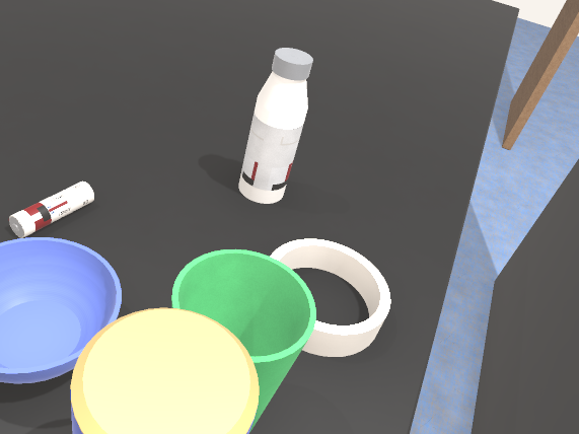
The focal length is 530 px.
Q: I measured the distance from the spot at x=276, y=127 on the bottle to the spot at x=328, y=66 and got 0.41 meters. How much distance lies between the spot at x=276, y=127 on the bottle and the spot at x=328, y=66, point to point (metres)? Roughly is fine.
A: 0.41
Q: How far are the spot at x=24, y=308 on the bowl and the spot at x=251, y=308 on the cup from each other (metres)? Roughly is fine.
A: 0.17
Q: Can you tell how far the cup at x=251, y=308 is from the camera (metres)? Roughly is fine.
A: 0.34
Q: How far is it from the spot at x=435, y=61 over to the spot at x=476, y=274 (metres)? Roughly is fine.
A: 1.1
